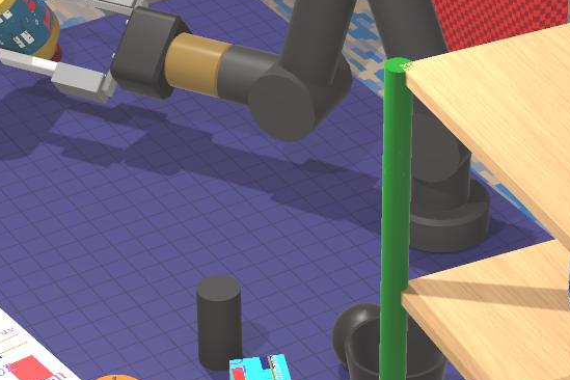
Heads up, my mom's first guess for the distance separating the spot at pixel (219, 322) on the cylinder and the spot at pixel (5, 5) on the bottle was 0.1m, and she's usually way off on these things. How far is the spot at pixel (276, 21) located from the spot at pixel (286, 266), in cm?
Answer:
Close to 43 cm.
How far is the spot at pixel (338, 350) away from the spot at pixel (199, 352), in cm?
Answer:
Looks like 12 cm.
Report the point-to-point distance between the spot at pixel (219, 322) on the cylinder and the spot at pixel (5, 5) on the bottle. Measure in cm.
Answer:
41 cm
